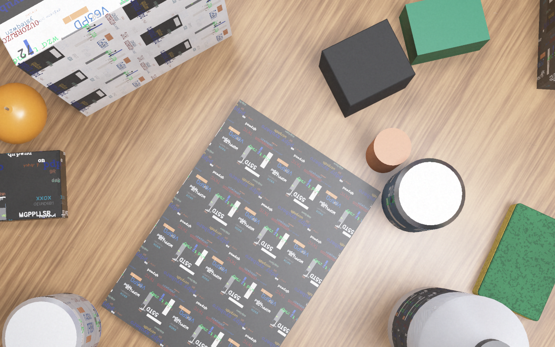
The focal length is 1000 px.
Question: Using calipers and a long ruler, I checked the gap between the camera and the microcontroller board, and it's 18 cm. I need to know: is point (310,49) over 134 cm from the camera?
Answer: No.

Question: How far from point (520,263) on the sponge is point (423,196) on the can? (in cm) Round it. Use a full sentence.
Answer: Going straight from point (423,196) on the can to point (520,263) on the sponge covers 15 cm.

